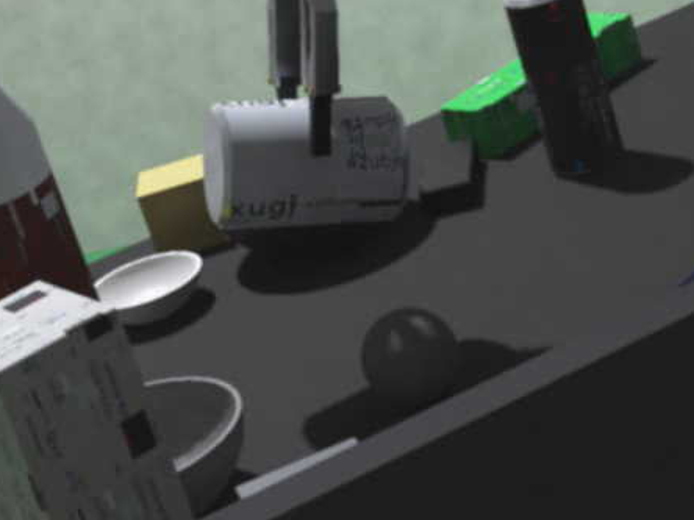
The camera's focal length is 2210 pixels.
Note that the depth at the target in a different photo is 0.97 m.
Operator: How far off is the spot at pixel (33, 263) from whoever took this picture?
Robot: 1.37 m
